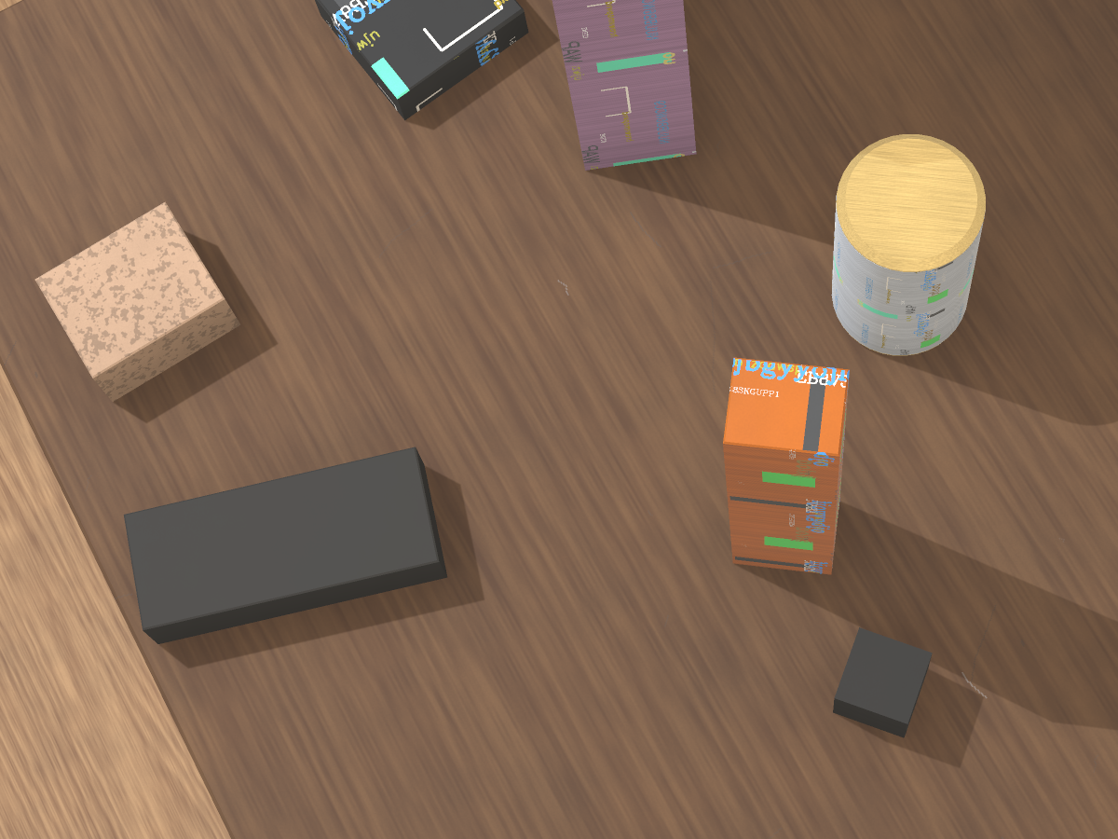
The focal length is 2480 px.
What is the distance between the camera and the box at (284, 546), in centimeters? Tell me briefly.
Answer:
Looks like 117 centimeters.
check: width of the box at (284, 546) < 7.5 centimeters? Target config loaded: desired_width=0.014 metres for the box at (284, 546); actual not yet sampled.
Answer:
yep
